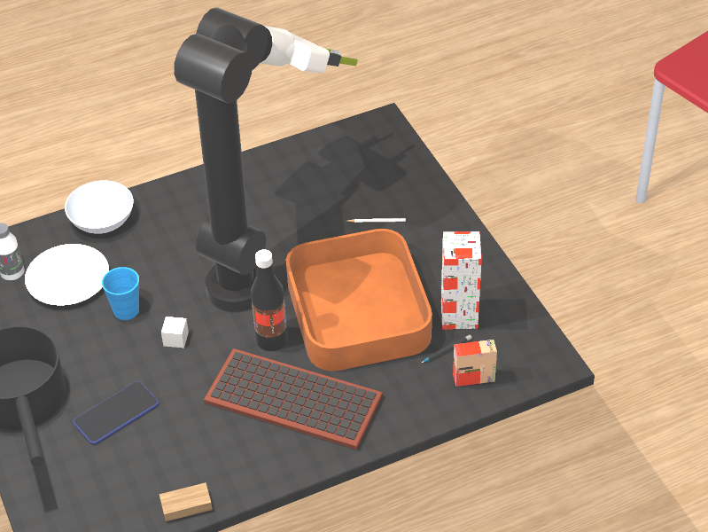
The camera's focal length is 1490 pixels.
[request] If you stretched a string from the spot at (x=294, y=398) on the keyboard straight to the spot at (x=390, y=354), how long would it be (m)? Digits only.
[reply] 0.2
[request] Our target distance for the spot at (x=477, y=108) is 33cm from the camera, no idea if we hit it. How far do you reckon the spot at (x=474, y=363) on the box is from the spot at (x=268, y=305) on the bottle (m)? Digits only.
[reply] 0.39
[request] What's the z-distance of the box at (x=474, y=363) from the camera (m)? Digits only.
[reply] 2.71
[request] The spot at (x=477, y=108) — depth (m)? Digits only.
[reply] 4.36
